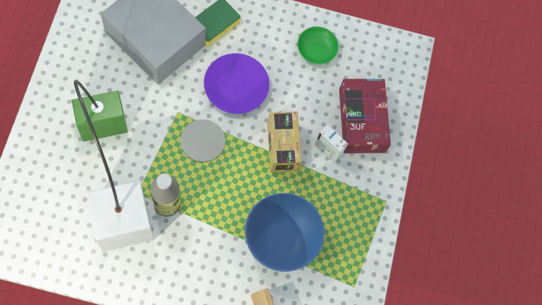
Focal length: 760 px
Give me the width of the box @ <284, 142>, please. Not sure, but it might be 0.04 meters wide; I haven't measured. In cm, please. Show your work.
Distance ~ 172.3 cm
Endpoints: (268, 143), (300, 141)
Size in the image = sqrt((300 - 268)**2 + (143 - 141)**2) = 32 px
Real size = distance * size in the image / focal length = 172.3 * 32 / 760 = 7.3 cm
